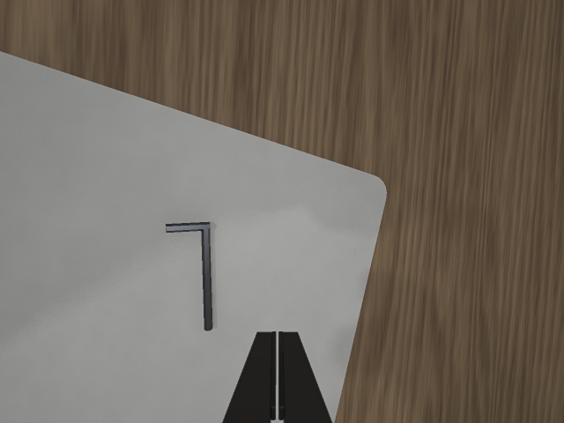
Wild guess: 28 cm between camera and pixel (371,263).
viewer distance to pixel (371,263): 25.5 cm
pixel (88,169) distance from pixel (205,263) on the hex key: 8.6 cm
